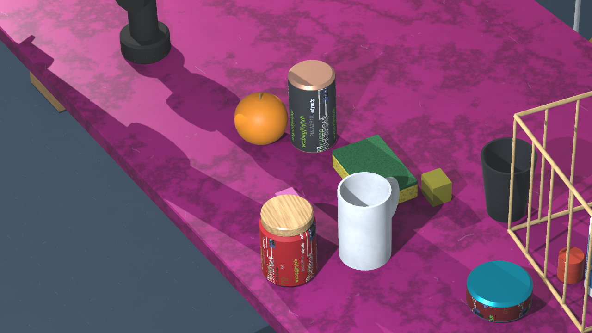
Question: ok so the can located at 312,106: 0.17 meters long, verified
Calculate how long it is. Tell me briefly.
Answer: 0.17 meters, as you mentioned.

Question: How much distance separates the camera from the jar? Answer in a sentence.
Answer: The camera is 3.22 meters from the jar.

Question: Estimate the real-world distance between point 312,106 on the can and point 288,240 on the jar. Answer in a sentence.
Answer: It comes to 0.34 meters.

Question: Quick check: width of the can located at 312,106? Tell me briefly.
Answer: 0.08 meters wide.

